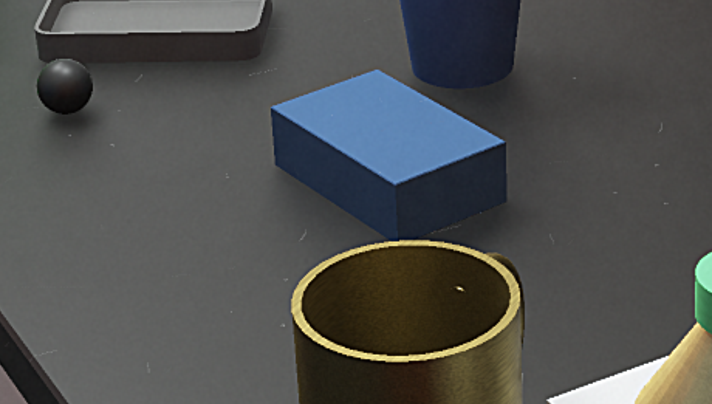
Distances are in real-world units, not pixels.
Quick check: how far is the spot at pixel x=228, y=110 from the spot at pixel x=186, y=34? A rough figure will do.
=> approx 0.06 m
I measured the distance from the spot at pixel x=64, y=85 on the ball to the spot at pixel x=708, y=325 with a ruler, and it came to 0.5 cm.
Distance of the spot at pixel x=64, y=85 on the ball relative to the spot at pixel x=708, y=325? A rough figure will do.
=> It looks closer to 0.5 m, so I'd double-check that 0.5 cm.
